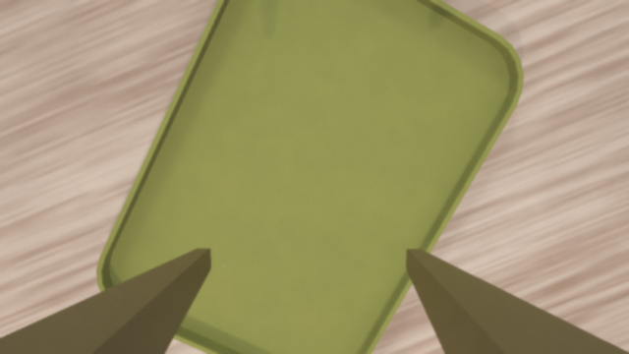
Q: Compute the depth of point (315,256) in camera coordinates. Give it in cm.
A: 24.1 cm
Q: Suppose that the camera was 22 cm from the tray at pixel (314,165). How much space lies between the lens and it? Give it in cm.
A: 22 cm
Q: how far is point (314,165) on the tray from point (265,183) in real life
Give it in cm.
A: 2.9 cm
